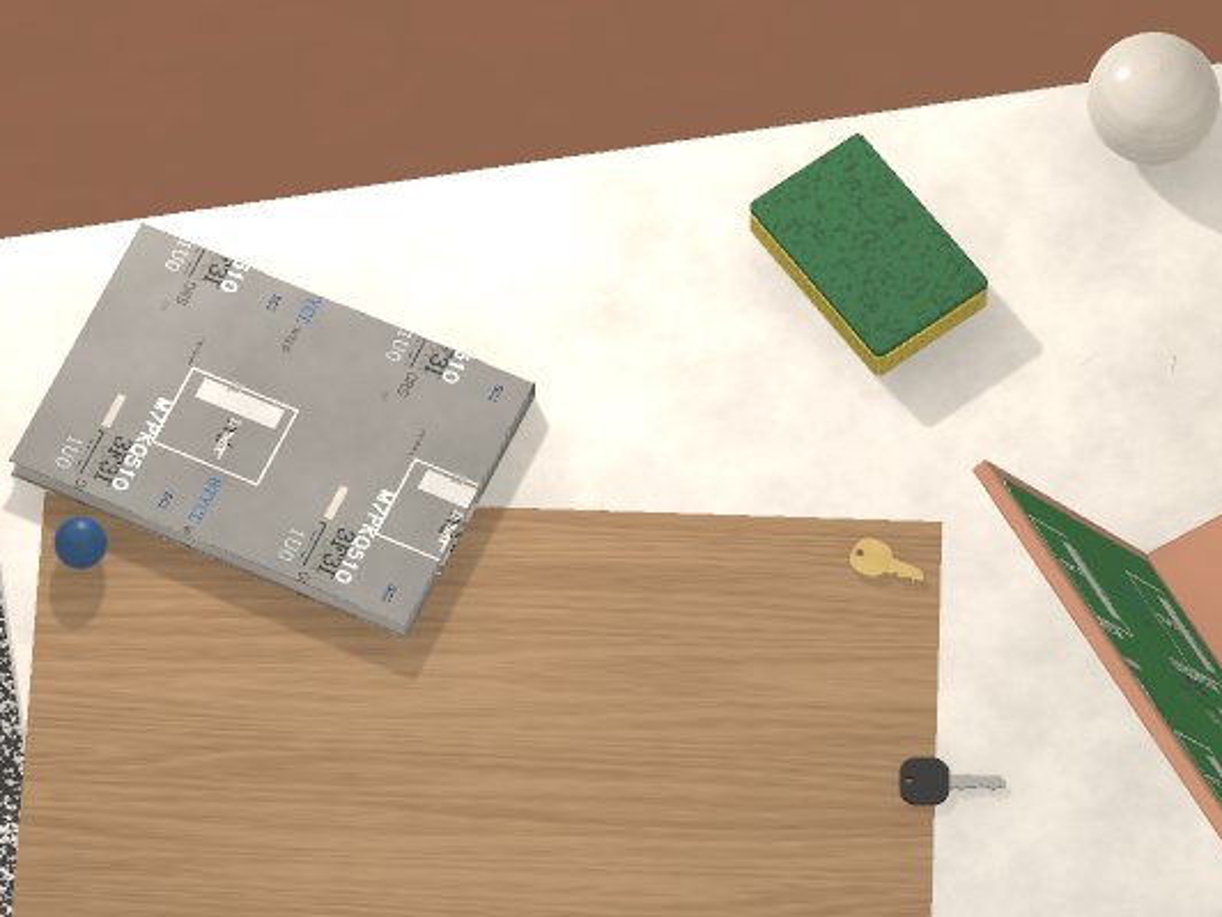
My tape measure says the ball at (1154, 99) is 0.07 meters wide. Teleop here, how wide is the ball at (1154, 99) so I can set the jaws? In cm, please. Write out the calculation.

True size ≈ 7.0 cm (as stated)
No estimate is needed, so the answer is 7.0 cm.
